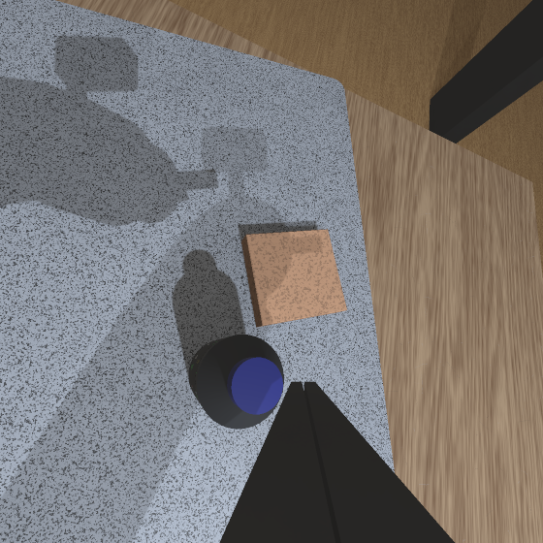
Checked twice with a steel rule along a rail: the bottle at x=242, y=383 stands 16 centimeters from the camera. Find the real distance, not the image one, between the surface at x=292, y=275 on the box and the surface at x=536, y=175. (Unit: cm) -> 247.5 cm
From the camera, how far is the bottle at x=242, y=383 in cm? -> 16 cm
